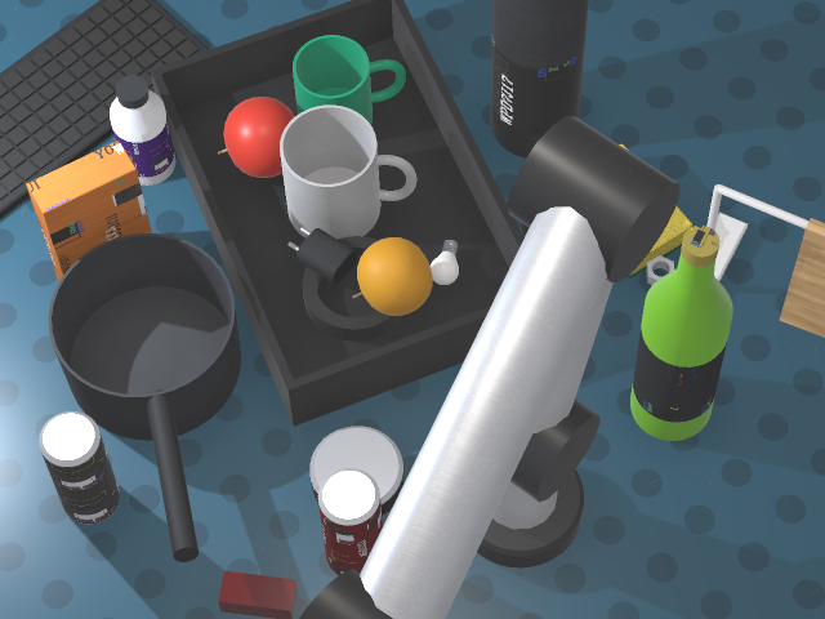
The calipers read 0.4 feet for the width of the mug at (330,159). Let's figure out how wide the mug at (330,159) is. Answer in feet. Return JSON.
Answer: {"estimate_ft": 0.4}
